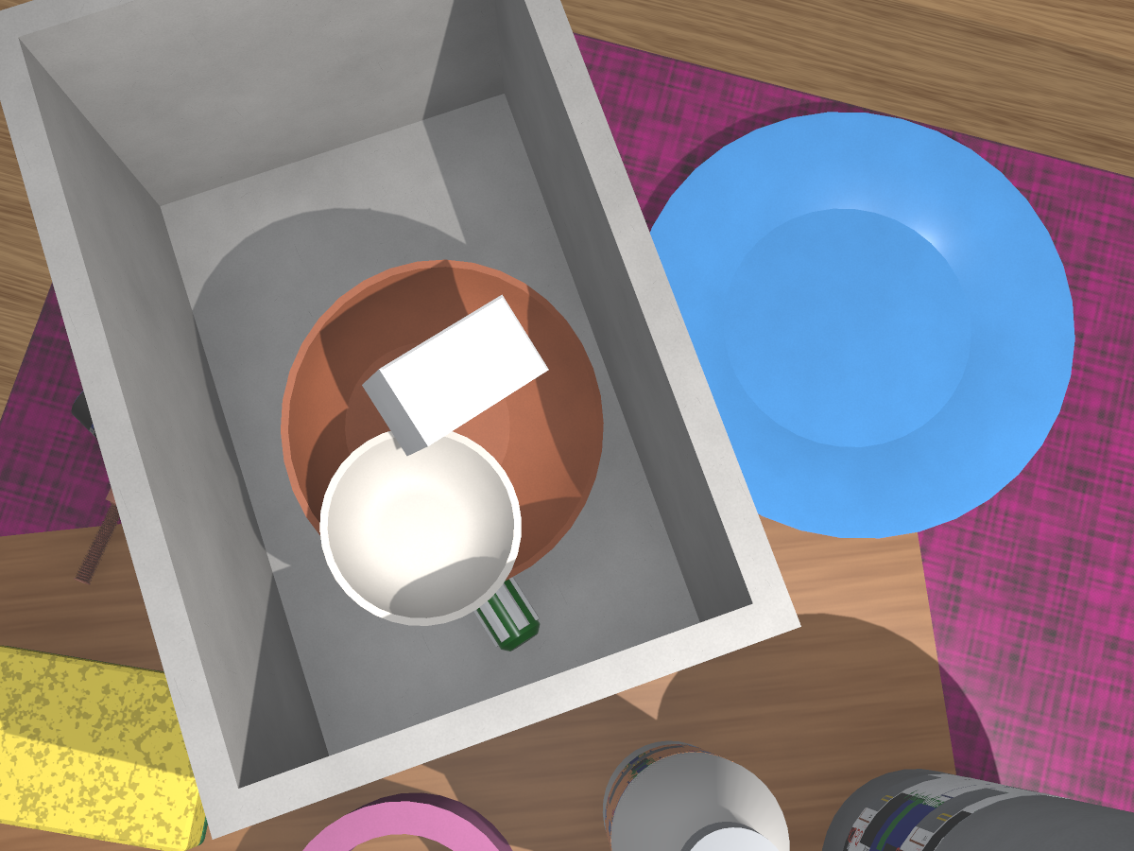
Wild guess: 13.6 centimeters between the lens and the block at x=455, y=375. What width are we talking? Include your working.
Distance ≈ 49.0 cm
Opposite edges: (430, 337), (478, 414)
Size in the image = sqrt((478 - 430)^2 + (414 - 337)^2) = 91 px
Focal length ≈ 1310 px
Real size = distance * size in the image / focal length = 49.0 * 91 / 1310 = 3.4 cm
